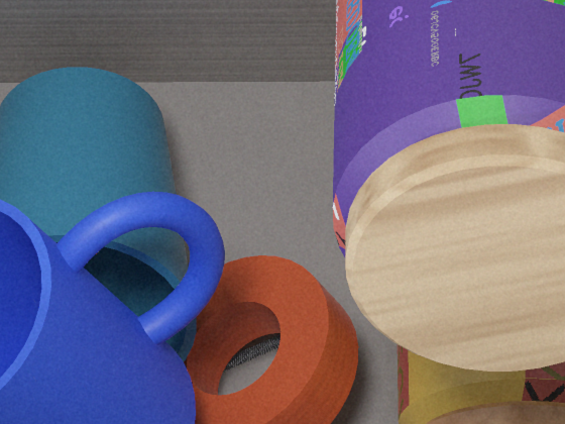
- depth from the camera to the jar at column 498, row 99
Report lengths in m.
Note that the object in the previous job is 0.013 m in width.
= 1.113
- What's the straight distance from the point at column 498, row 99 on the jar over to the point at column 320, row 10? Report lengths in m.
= 0.213
